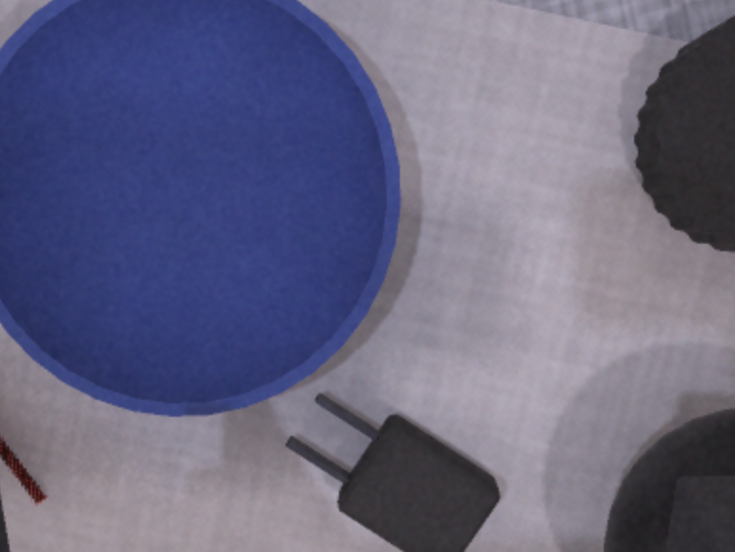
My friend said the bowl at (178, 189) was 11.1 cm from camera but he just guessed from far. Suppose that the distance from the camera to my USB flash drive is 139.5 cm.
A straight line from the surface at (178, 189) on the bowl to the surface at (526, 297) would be 8.7 cm long.
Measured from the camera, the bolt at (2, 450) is 23.2 cm away.
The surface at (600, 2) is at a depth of 22.9 cm.
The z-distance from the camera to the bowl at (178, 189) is 22.9 cm.
